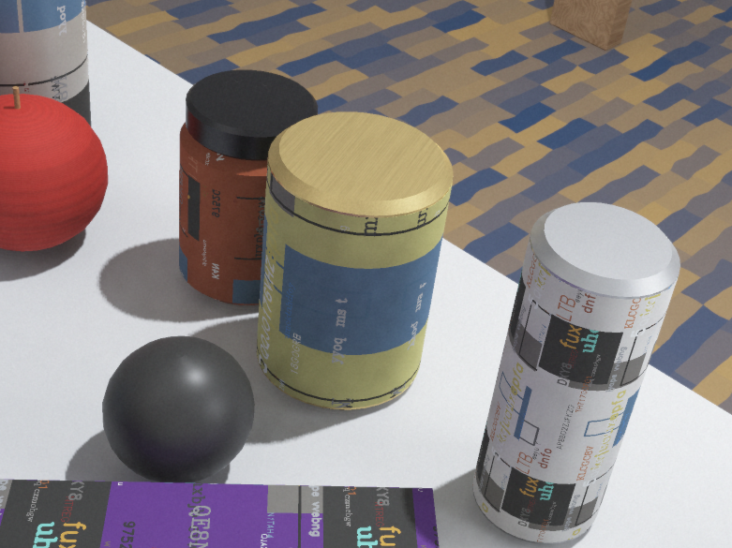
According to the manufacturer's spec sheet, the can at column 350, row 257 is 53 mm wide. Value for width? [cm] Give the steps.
True size ≈ 5.3 cm, as given
No estimate is needed, so the answer is 5.3 cm.
